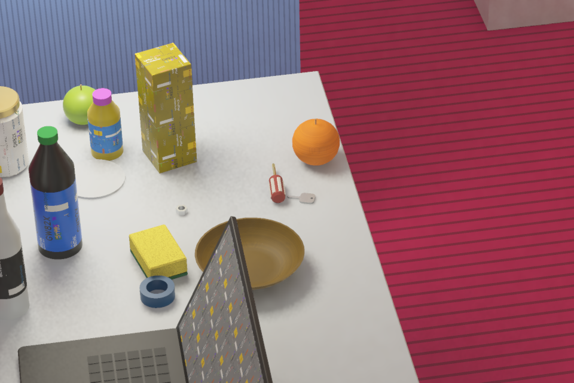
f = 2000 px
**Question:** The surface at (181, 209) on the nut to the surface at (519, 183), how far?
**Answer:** Approx. 4 feet

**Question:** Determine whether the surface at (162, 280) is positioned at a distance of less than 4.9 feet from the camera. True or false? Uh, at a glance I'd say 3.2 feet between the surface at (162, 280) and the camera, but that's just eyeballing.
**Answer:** False

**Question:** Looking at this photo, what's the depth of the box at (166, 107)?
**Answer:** Approx. 10.3 feet

